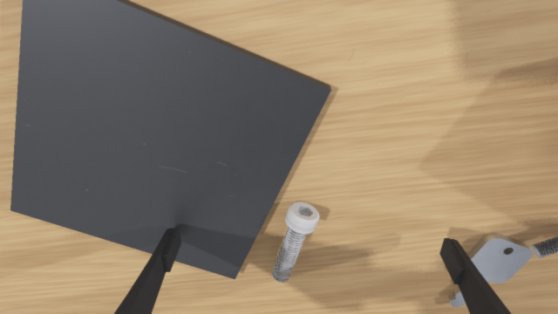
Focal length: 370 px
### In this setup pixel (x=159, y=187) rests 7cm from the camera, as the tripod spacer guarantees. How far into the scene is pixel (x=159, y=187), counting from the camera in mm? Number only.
70

